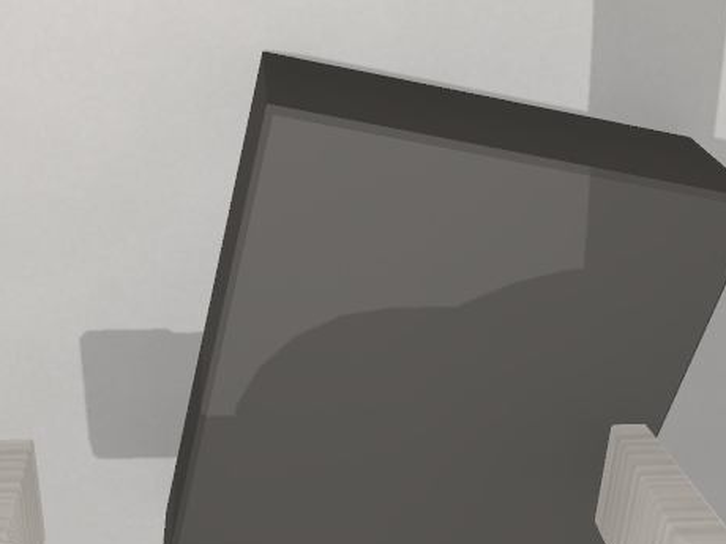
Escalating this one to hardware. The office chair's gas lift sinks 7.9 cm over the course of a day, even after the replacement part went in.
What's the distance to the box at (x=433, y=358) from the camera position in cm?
~12.1 cm
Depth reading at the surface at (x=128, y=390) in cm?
~14.5 cm
